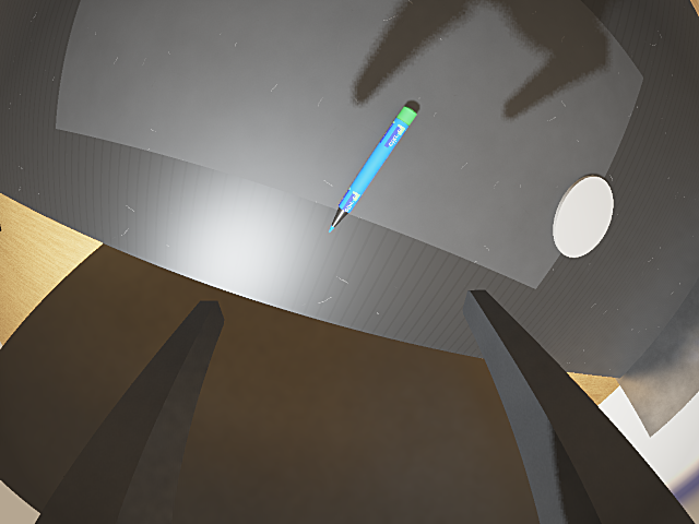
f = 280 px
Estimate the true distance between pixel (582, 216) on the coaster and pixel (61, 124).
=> 535 mm
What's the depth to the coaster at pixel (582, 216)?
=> 218 mm
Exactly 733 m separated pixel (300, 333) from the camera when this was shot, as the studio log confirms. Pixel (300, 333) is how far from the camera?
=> About 733 mm, going by the photo. Is 733 m a typo?
